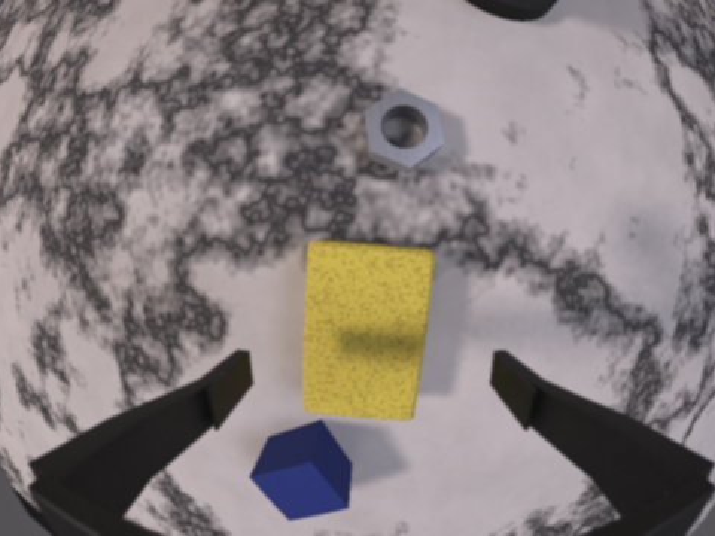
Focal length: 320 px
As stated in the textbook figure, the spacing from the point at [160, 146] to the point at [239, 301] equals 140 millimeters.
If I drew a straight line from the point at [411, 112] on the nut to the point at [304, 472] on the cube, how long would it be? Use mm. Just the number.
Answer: 244
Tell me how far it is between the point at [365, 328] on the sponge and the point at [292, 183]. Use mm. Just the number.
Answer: 107
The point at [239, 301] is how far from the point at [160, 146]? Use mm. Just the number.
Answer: 140
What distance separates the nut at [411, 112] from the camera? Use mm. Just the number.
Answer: 185
